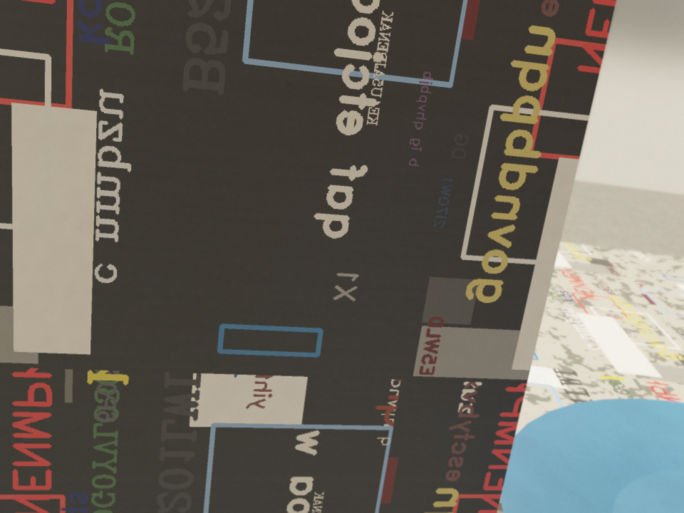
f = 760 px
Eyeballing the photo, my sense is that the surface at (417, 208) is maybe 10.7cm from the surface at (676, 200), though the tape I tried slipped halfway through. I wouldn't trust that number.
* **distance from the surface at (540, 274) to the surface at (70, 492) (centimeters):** 17.9
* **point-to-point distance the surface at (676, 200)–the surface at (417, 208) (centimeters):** 489.2
